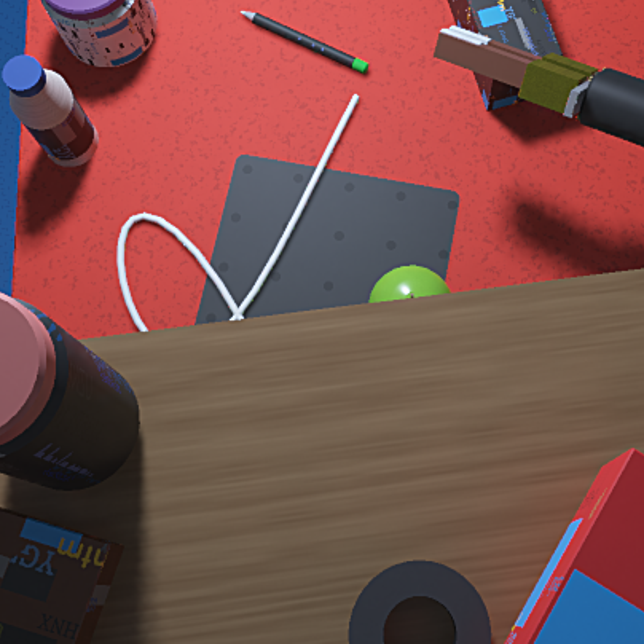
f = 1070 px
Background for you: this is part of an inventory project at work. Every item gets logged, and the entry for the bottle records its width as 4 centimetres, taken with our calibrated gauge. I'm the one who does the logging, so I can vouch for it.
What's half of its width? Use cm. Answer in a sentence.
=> It works out to 2cm.
